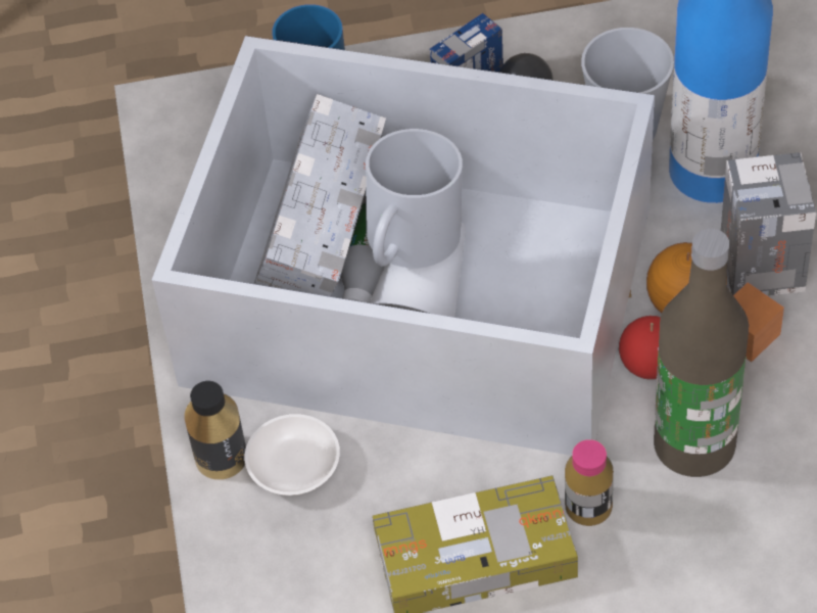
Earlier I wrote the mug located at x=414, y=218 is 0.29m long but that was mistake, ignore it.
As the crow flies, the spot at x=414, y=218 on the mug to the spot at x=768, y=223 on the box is 0.33m.
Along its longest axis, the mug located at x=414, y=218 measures 0.13m.
